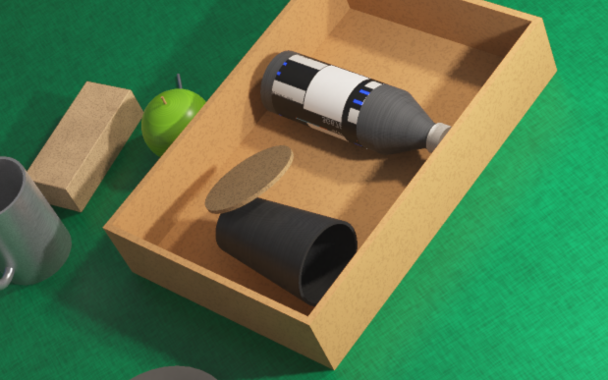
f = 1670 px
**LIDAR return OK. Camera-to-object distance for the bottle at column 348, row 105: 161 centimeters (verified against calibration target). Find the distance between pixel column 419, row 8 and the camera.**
Approx. 169 centimeters.

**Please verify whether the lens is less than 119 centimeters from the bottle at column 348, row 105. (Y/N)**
N.

